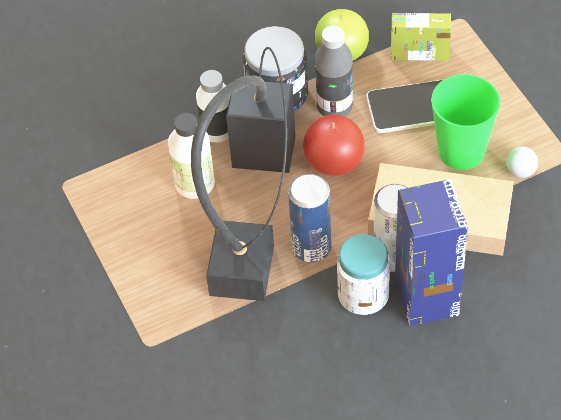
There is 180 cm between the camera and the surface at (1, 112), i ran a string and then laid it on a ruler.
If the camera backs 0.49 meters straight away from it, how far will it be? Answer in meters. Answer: 2.29
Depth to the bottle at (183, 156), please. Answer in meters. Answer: 1.66
